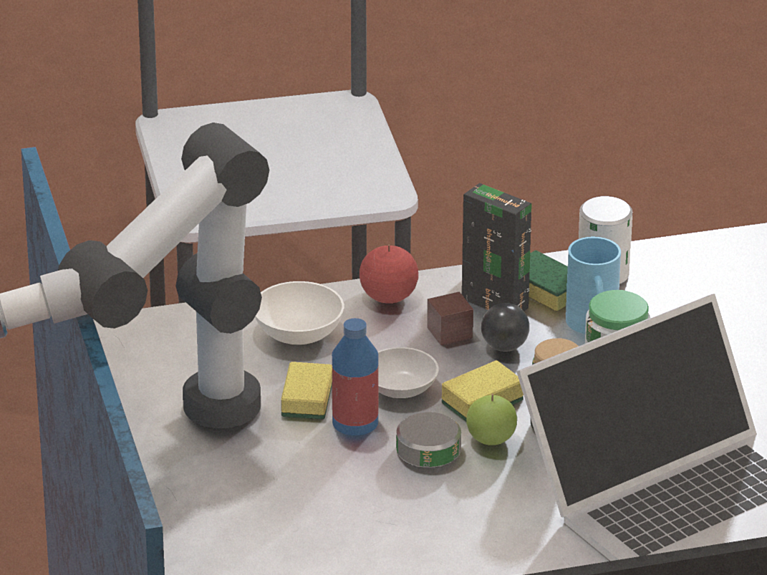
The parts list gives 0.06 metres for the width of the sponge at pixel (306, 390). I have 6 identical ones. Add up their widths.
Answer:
0.36 metres
